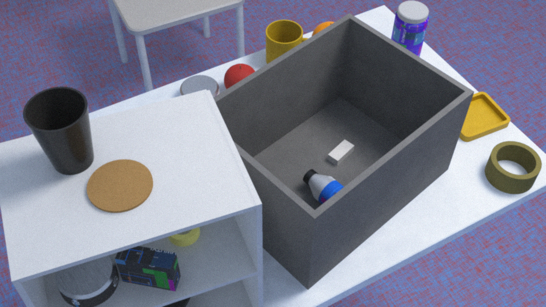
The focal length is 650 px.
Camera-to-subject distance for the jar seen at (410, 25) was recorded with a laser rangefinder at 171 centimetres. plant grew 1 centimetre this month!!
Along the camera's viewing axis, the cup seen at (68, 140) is 97 centimetres out.
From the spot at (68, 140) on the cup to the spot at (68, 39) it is 267 centimetres.
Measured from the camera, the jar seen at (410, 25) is 171 centimetres away.
